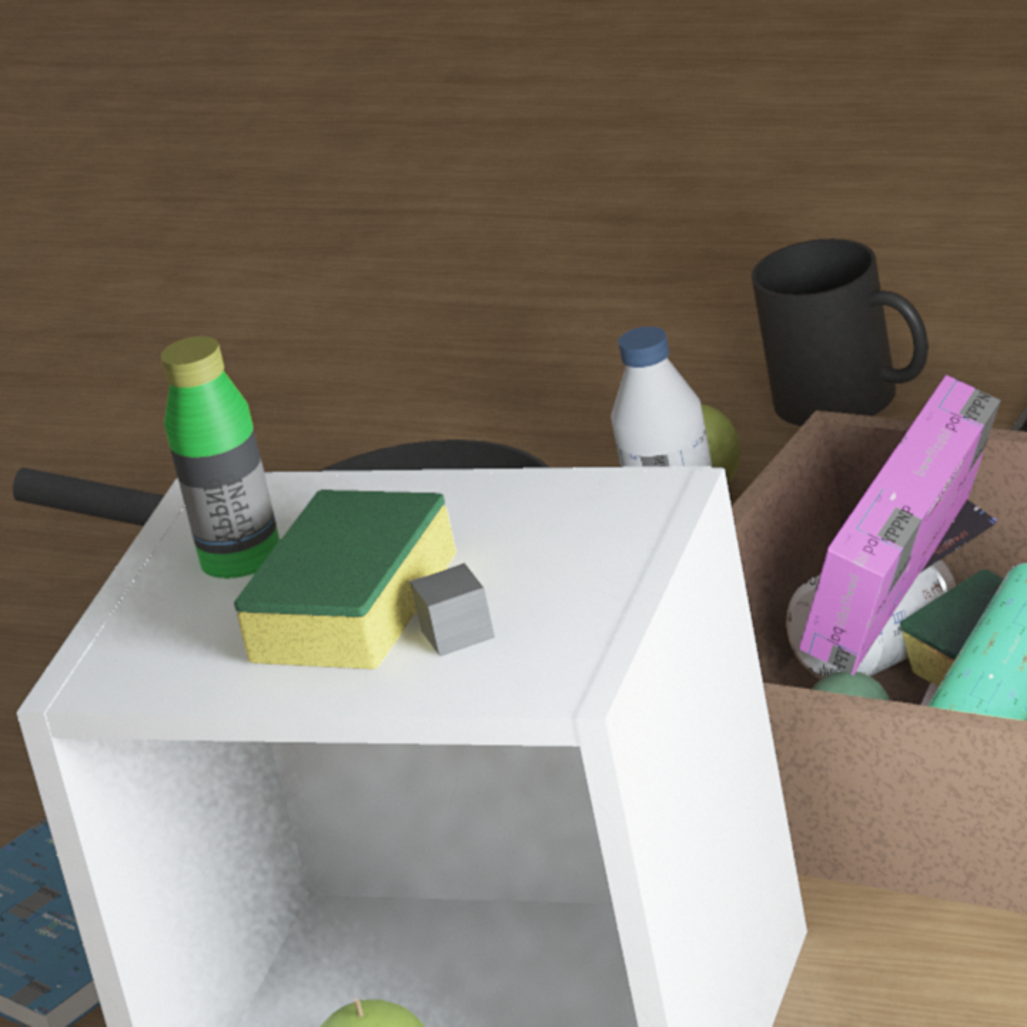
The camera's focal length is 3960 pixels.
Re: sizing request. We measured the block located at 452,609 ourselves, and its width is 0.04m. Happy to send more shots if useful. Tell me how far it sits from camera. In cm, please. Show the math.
True size ≈ 4.0 cm (from the question)
Edges: (419, 620), (485, 598)
Size in the image = √((485 - 419)² + (620 - 598)²) = 70 px
Depth = focal length · true size / size in the image = 3960 · 4.0 / 70 = 226.3 cm
